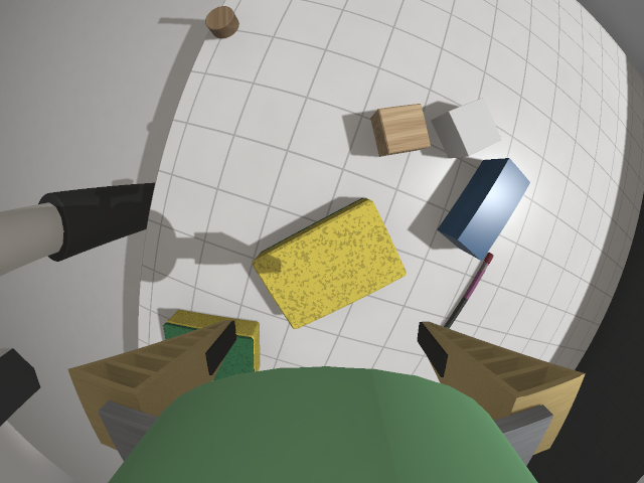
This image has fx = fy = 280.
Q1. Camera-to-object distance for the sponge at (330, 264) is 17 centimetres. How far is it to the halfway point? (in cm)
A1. 8.5 centimeters

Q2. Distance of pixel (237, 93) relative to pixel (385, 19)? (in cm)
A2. 12.2 centimeters

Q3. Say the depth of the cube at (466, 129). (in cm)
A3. 14.5 centimeters

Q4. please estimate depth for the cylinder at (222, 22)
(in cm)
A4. 14.1 centimeters

